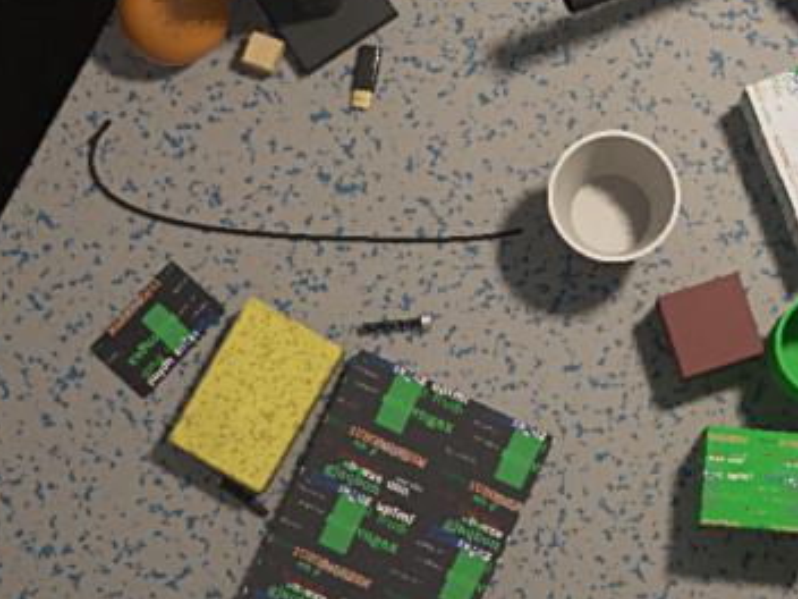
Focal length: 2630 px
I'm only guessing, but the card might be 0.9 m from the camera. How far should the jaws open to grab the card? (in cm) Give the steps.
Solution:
Depth: about 185.7 cm
Opposite edges: (131, 305), (184, 354)
Apparent size = sqrt((184 - 131)^2 + (354 - 305)^2) = 72 px
True size = depth * apparent size / focal length = 185.7 * 72 / 2630 = 5.1 cm
